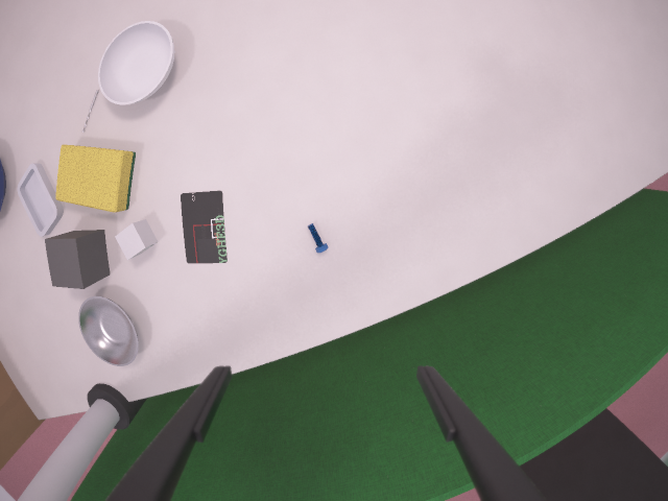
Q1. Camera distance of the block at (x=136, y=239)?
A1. Roughly 320 mm

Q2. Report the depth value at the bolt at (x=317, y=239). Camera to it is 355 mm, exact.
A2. 355 mm

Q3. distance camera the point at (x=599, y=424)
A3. Roughly 1025 mm

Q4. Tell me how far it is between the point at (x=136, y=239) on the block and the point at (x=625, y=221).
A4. Roughly 1116 mm

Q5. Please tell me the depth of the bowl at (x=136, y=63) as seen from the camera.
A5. Roughly 297 mm

